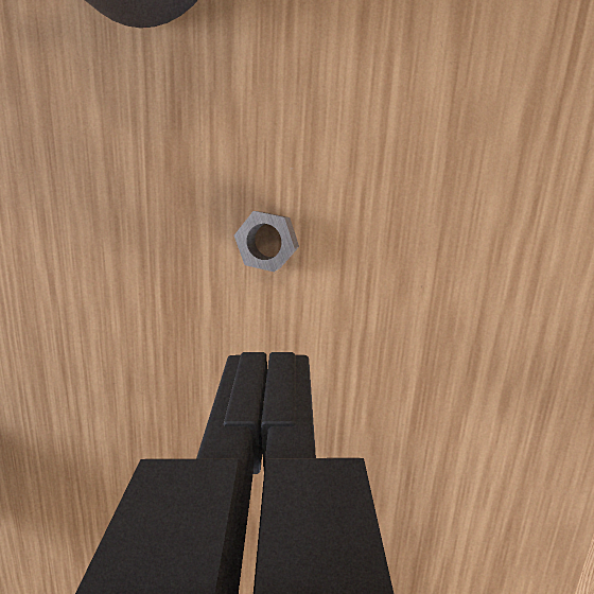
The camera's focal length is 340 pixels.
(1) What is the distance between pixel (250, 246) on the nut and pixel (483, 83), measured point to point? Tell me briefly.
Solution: The straight-line distance between pixel (250, 246) on the nut and pixel (483, 83) is 12cm.
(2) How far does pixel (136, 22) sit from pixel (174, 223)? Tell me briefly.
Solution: From pixel (174, 223) to pixel (136, 22) it is 9cm.
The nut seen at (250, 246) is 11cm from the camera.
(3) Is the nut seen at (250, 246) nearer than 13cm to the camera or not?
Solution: Yes
